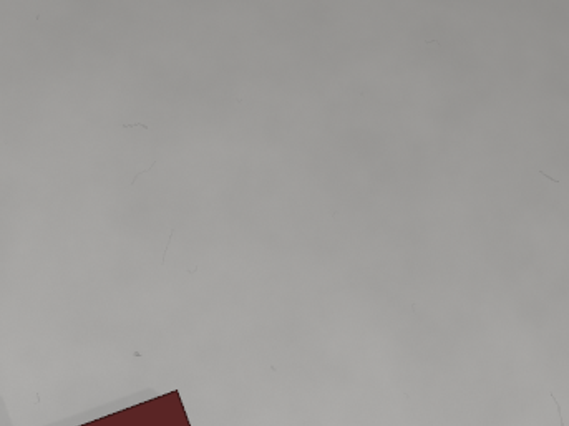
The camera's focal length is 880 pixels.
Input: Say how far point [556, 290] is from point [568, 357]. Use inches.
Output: 1.3 inches
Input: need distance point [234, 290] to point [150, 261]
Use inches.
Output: 1.7 inches
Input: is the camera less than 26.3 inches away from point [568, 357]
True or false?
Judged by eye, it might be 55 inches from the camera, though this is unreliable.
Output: true
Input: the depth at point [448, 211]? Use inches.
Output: 17.8 inches
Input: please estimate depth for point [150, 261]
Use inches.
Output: 16.4 inches
